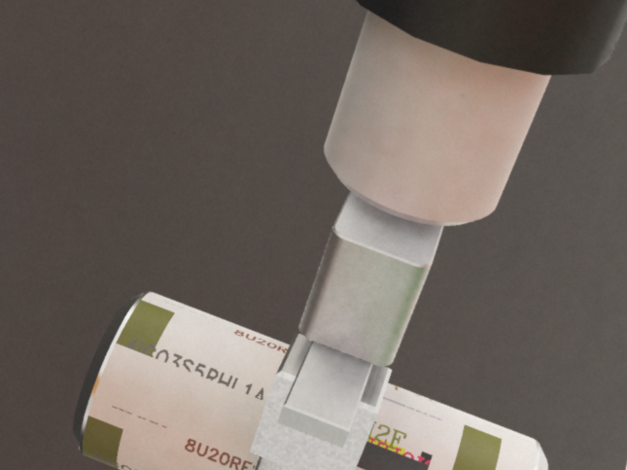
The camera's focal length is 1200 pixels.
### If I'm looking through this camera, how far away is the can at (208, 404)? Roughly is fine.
About 13 inches

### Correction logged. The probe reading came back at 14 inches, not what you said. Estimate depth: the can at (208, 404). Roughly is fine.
14 inches

